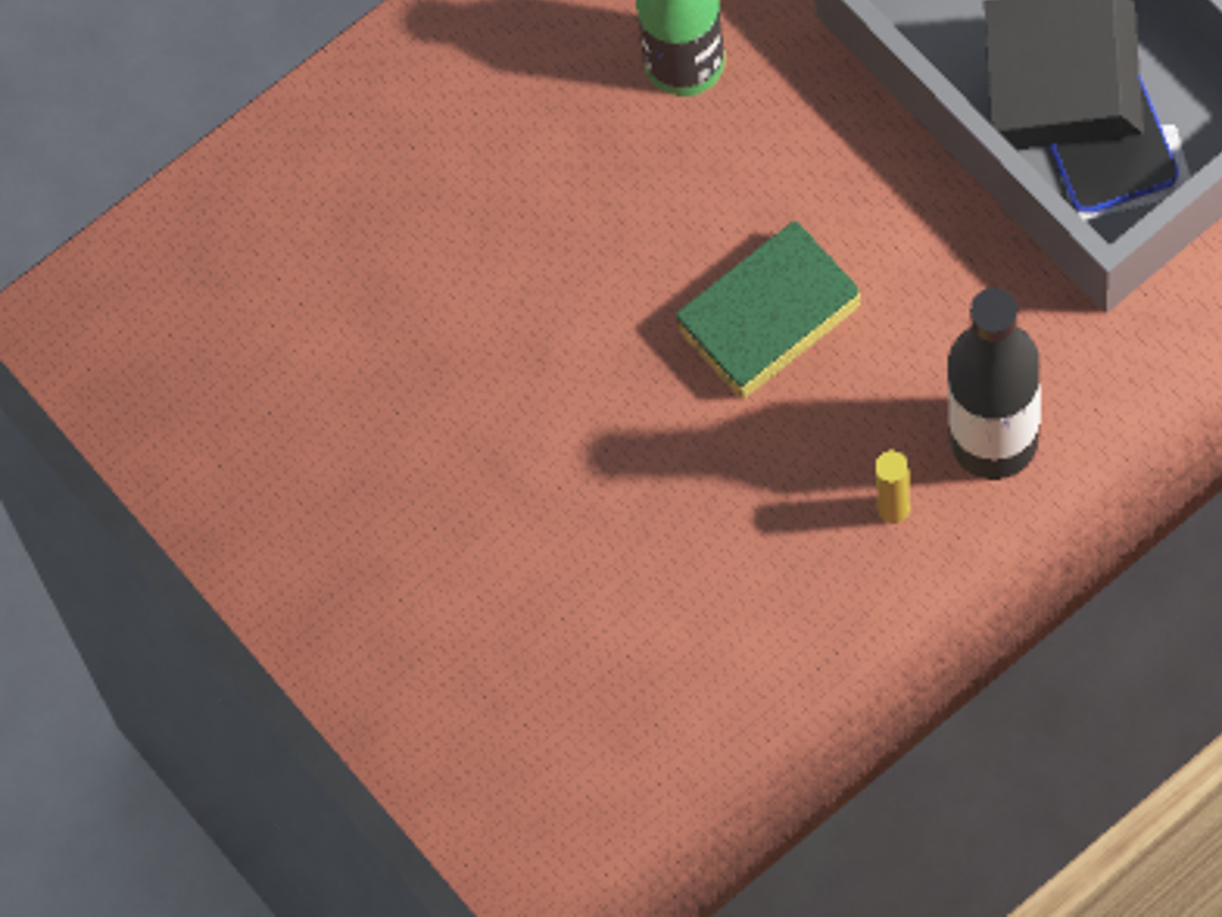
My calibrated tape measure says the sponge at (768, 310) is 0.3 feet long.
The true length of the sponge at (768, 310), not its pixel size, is 0.3 feet.
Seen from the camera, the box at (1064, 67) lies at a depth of 9.8 feet.
